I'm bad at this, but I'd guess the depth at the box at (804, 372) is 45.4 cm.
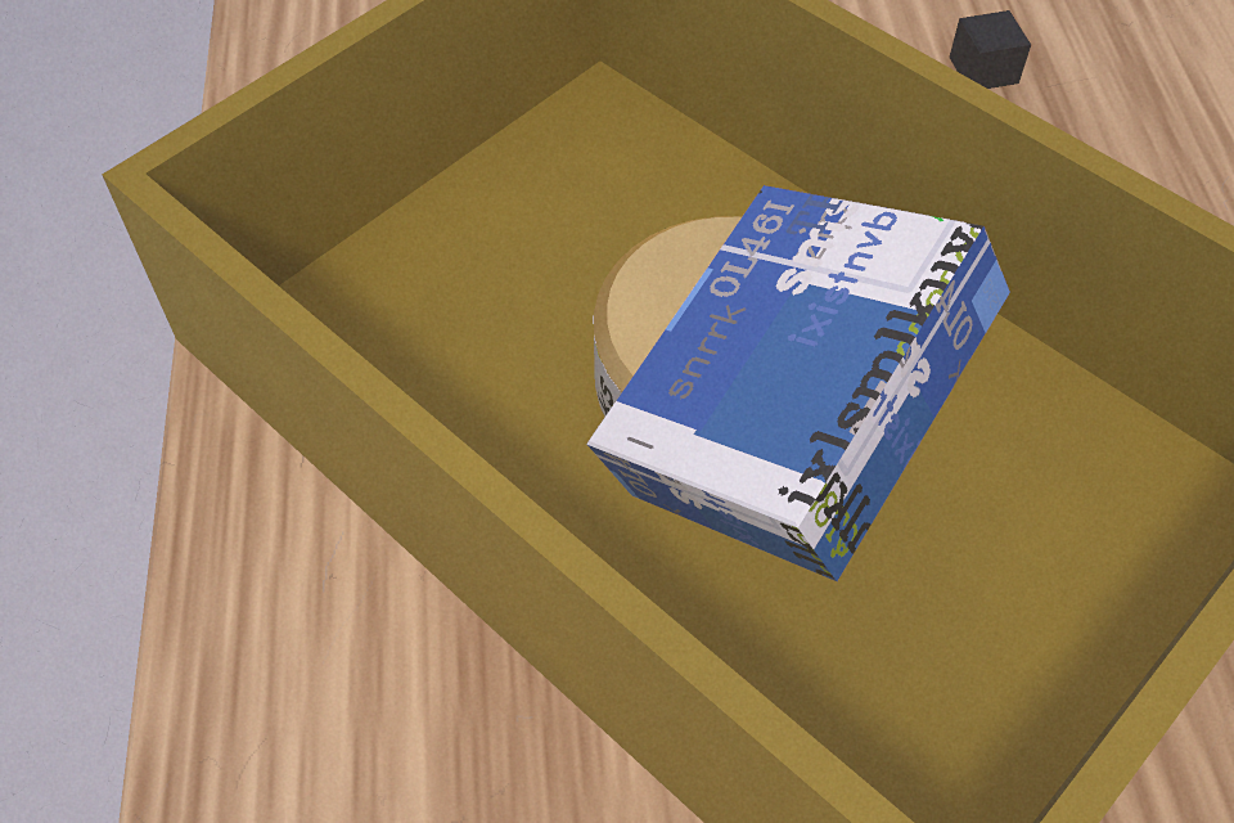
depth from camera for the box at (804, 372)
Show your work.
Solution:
Real size ≈ 7.3 cm
Edges: (691, 291), (926, 431)
Size in pixels = √((926 − 691)² + (431 − 291)²) = 274 px
Focal length ≈ 1300 px
Depth = focal length × real size ÷ size in pixels = 1300 × 7.3 ÷ 274 = 34.6 cm
